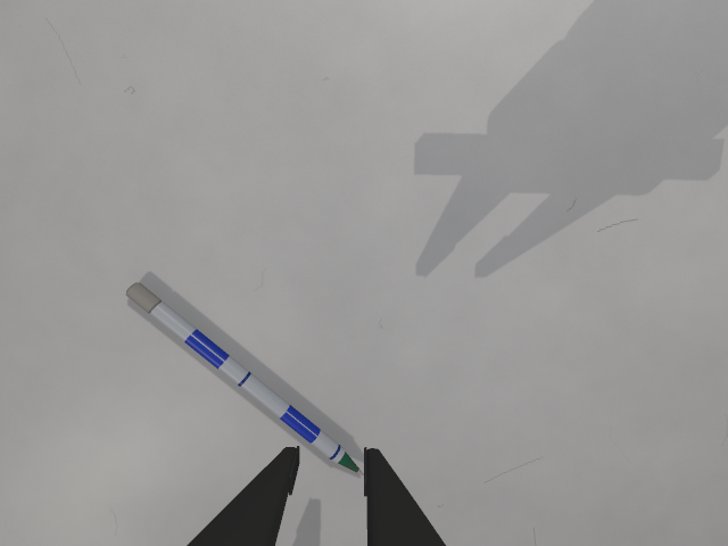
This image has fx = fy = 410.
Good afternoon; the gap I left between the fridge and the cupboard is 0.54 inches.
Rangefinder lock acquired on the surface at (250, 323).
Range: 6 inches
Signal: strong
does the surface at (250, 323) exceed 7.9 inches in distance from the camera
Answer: no
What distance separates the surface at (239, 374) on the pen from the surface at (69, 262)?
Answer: 2.9 inches
